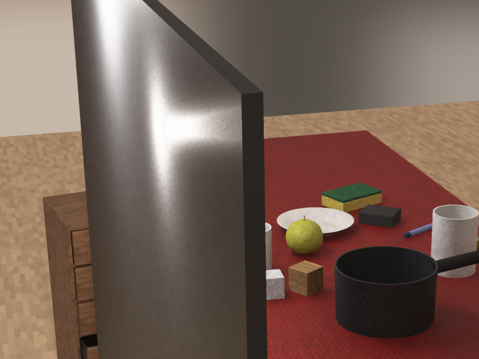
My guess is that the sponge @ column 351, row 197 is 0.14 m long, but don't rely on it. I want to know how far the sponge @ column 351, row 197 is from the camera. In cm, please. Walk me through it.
Physical span ≈ 13.3 cm
Endpoints: (322, 205), (381, 190)
Span in pixels = √((381 − 322)² + (205 − 190)²) = 61 px
Focal length ≈ 1090 px
Depth = focal length × physical span / span in pixels = 1090 × 13.3 / 61 = 237.7 cm
